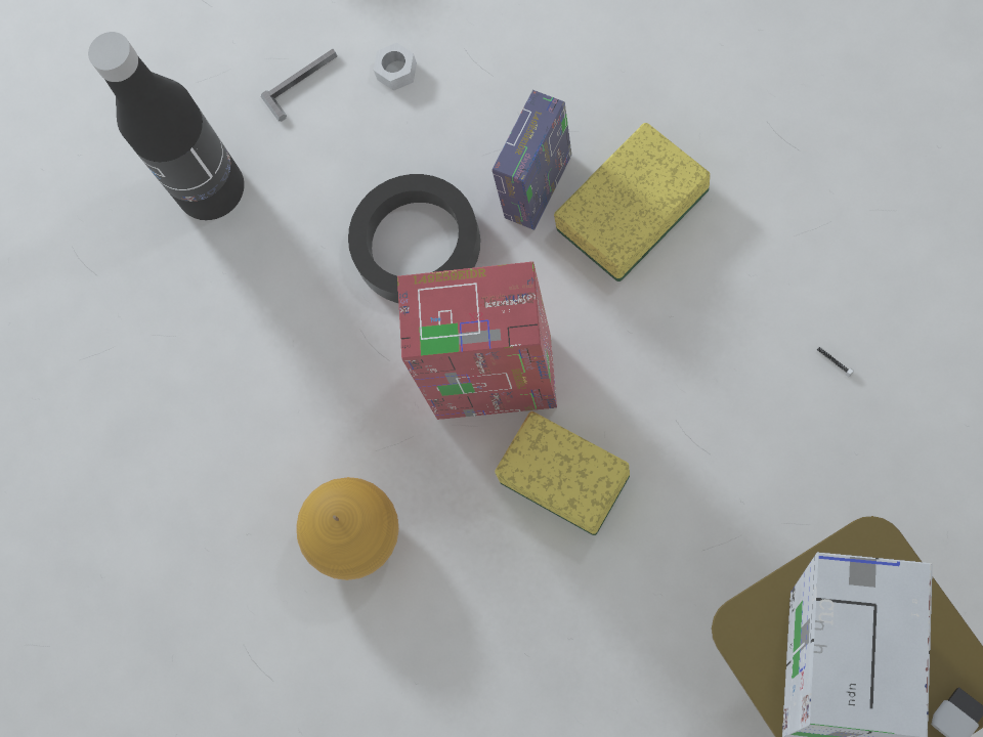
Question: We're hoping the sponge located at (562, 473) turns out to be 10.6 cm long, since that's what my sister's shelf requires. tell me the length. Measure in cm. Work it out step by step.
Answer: Distance from the camera ~ 104.5 cm
Opposite edges: (511, 443), (614, 501)
Span in pixels = sqrt((614 - 511)**2 + (501 - 443)**2) = 118 px
Focal length ~ 1390 px
Physical span = distance from the camera * span in pixels / focal length = 104.5 * 118 / 1390 = 8.9 cm
